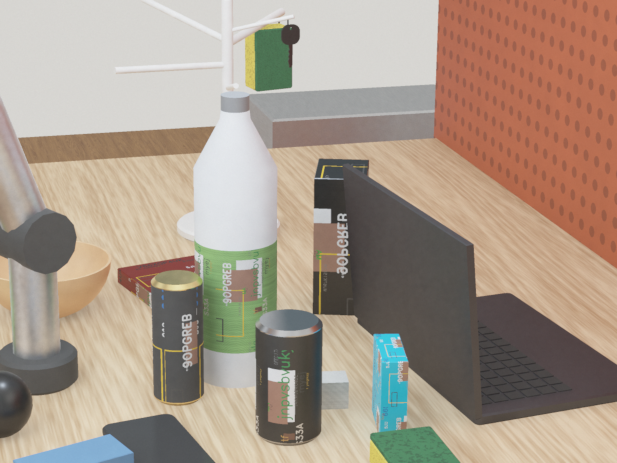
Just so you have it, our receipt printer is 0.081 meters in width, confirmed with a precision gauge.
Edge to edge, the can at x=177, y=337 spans 0.05 meters.
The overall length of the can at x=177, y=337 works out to 0.14 meters.
